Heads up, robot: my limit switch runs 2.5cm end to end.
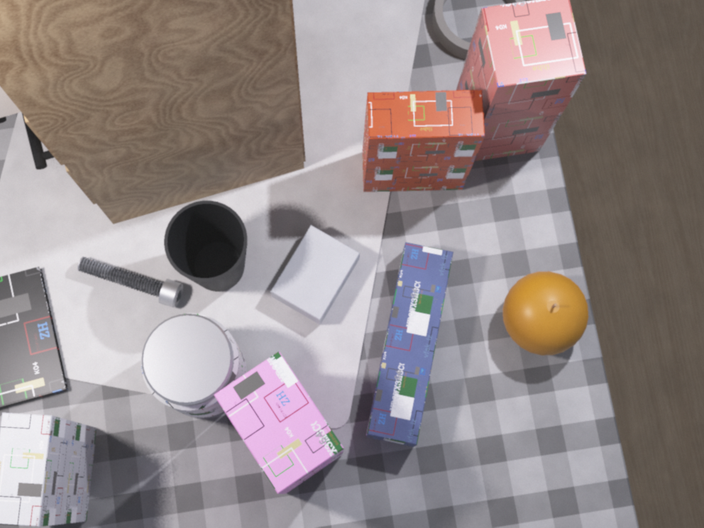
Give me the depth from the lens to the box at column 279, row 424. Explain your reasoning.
Actual size ~ 9.8 cm
Edges: (245, 373), (313, 474)
Apparent size = sqrt((313 - 245)**2 + (474 - 373)**2) = 122 px
Focal length ~ 1060 px
Distance = focal length * actual size / apparent size = 1060 * 9.8 / 122 = 85.1 cm
